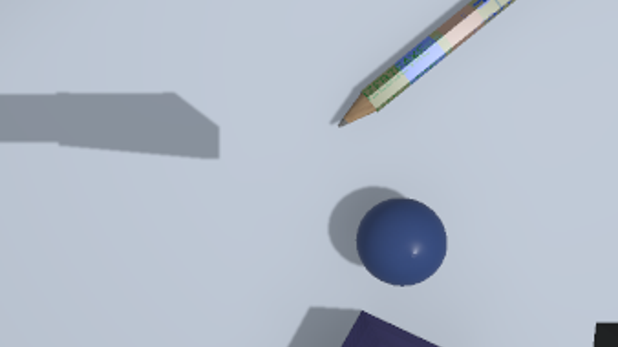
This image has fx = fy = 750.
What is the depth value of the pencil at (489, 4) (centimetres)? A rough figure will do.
24
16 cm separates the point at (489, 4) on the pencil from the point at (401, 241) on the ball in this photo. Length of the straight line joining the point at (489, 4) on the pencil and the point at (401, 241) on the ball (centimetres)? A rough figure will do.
16
